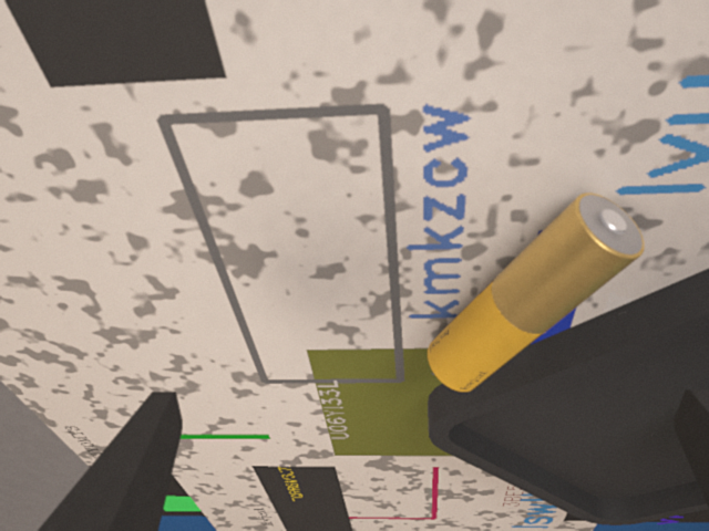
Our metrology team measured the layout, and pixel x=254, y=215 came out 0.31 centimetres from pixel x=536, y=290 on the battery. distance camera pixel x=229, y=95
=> approx. 12.4 centimetres
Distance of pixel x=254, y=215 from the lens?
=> approx. 15 centimetres
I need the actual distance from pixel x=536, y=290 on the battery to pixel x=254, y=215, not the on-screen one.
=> 0.31 centimetres can't be right. It looks like about 6.9 centimetres.
